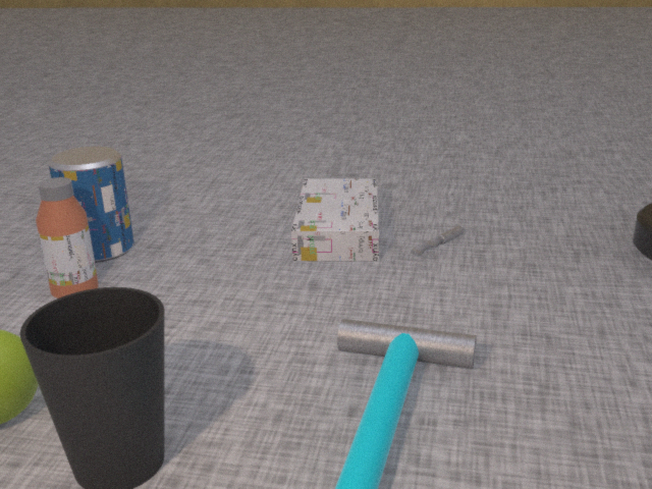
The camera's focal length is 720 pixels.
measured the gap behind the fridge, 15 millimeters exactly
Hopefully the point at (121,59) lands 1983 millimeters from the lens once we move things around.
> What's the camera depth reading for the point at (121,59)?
1924 millimeters
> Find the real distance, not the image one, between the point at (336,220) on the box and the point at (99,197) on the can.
249 millimeters
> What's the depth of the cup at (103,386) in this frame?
413 millimeters
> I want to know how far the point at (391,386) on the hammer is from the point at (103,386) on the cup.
202 millimeters
